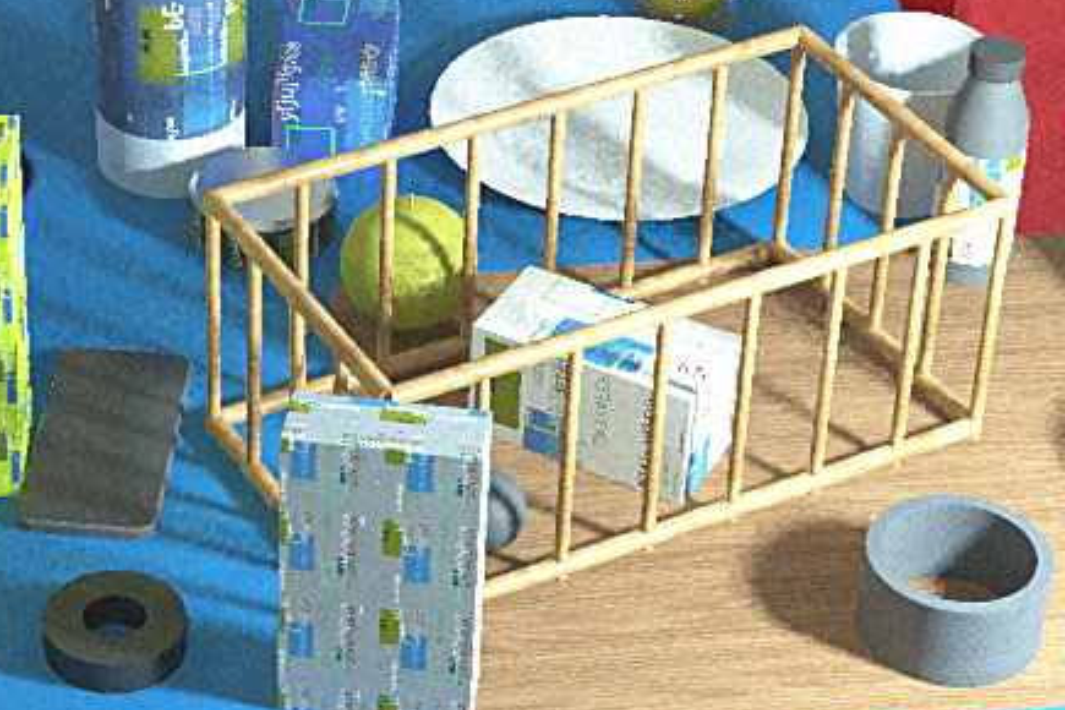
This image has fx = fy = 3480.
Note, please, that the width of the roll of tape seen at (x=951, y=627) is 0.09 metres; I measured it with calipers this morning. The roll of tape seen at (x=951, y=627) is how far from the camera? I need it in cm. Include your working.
Physical size = 9.0 cm (as stated)
Opposite edges: (862, 575), (1046, 606)
Size in the image = sqrt((1046 - 862)^2 + (606 - 575)^2) = 187 px
Depth = focal length * physical size / size in the image = 3480 * 9.0 / 187 = 167.5 cm
